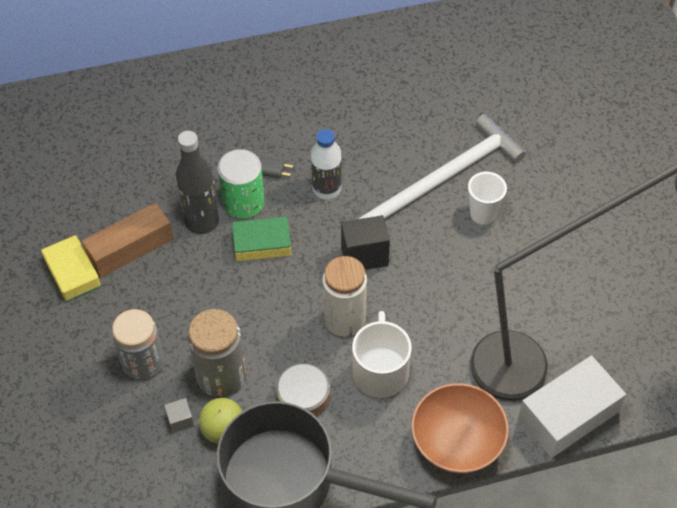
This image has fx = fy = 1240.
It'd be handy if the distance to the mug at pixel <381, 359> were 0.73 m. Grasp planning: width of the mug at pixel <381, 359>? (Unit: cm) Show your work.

Depth ≈ 201.2 cm
Opposite edges: (353, 354), (409, 354)
Size in the image = 409 − 353 = 56 px
True size = depth × size in the image ÷ focal length = 201.2 × 56 ÷ 1240 = 9.1 cm
